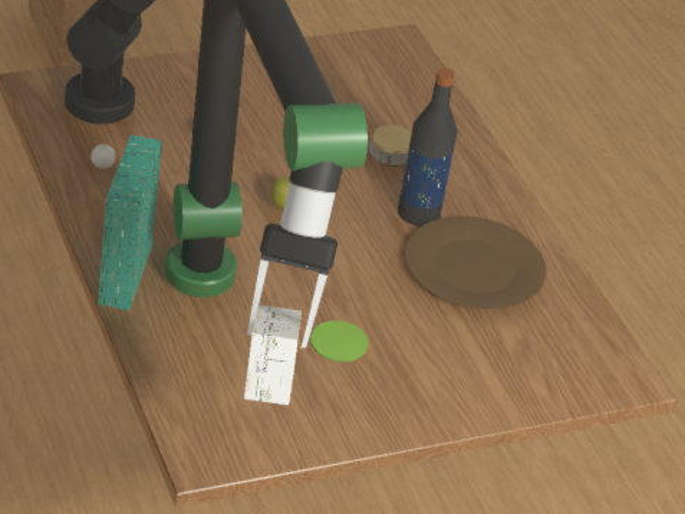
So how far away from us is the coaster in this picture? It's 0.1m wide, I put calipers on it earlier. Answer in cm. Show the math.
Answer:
True span ≈ 10.0 cm (as stated)
Opposite edges: (310, 340), (366, 340)
Span in pixels = 366 − 310 = 56 px
Focal length ≈ 2090 px
Distance from the camera = focal length × true span ÷ span in pixels = 2090 × 10.0 ÷ 56 = 373.2 cm
